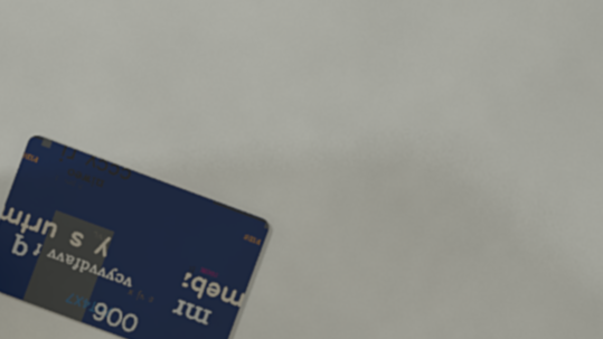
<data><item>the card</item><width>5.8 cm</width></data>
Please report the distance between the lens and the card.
39 cm
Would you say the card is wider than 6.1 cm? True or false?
false
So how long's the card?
9.3 cm
